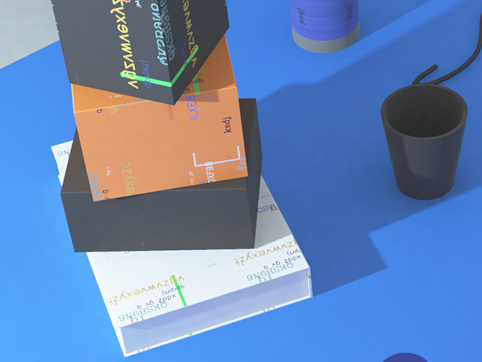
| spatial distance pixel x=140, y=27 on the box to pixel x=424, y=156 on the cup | 11.4 inches |
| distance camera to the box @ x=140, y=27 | 38.9 inches |
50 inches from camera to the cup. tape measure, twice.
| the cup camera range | 50 inches |
